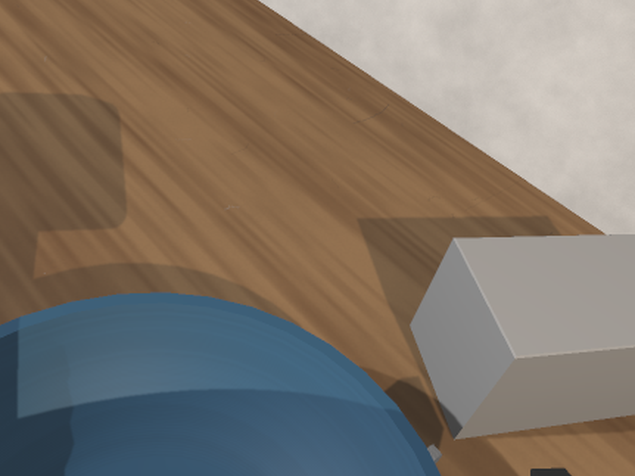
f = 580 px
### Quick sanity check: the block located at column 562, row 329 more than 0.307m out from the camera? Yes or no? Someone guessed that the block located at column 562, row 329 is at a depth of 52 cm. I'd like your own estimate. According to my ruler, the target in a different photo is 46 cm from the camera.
No

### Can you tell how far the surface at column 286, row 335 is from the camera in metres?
Roughly 0.13m

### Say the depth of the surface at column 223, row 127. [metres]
Roughly 0.227m

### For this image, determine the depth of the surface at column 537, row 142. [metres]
Roughly 0.552m

